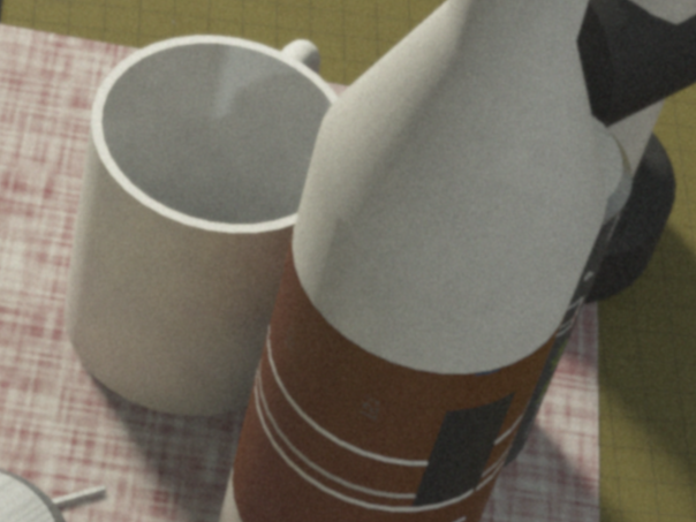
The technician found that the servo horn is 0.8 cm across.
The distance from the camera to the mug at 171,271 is 70.1 cm.
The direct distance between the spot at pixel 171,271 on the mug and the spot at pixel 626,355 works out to 18.7 cm.
